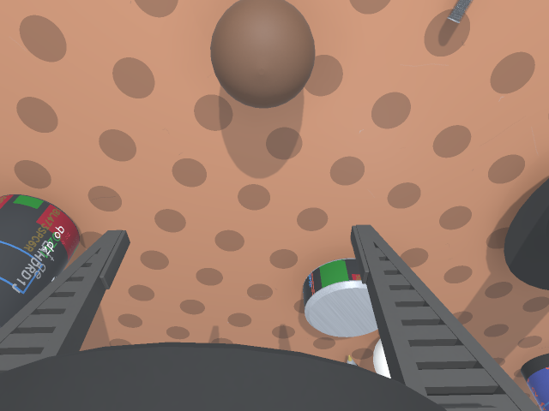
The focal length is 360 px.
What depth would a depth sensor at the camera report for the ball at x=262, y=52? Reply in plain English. About 16.9 cm from the camera.
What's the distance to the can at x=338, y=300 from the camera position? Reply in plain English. Somewhere near 32 cm.
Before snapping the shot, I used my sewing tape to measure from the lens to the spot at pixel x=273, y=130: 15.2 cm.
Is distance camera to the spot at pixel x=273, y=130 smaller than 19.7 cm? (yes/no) Yes
